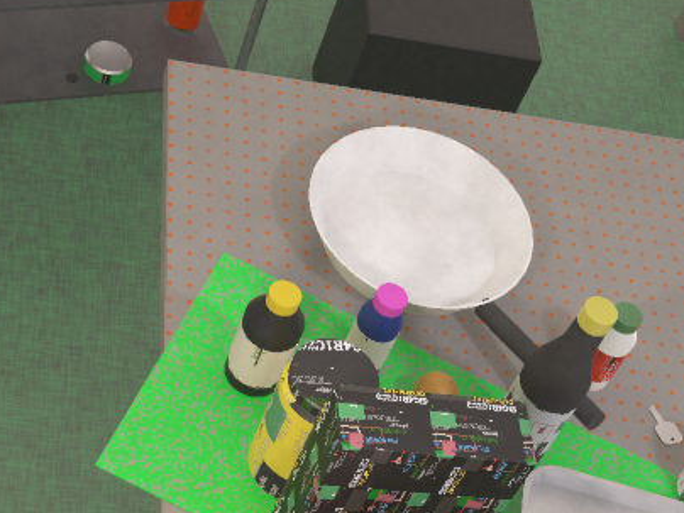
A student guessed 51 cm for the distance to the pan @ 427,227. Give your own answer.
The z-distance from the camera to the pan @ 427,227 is 169 cm.
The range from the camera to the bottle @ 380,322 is 148 cm.
